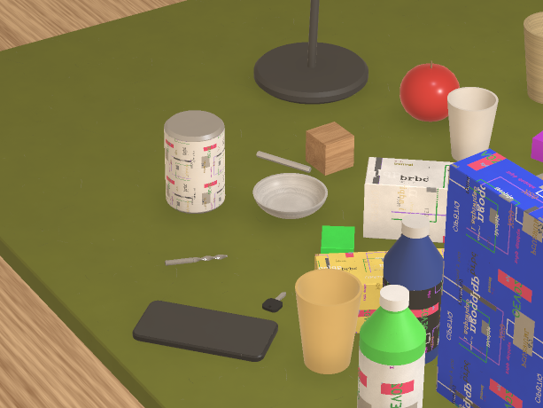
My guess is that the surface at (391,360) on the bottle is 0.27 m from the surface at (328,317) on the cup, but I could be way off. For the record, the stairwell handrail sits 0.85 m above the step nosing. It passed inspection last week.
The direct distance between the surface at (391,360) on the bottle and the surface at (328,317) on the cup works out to 0.13 m.
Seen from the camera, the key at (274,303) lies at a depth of 2.32 m.
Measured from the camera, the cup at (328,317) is 2.16 m away.
